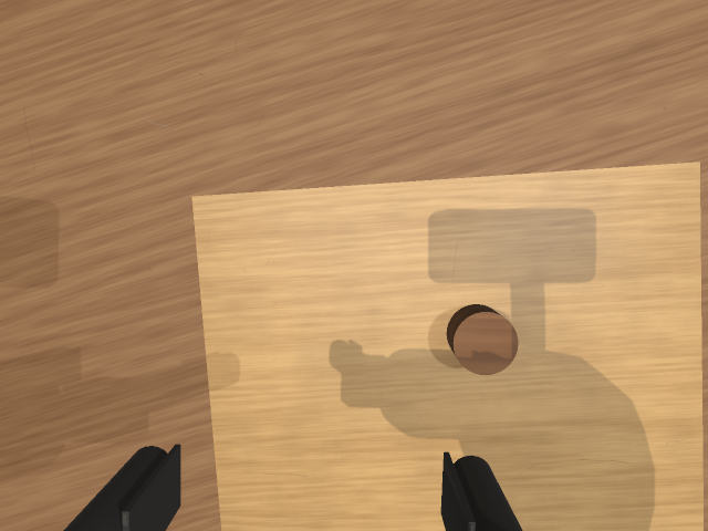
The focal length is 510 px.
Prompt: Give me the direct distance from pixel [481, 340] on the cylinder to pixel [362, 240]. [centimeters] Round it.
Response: 10

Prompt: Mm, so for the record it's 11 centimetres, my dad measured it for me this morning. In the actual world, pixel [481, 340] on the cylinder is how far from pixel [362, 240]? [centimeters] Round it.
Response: 11

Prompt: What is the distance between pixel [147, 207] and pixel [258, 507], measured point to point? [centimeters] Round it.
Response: 24

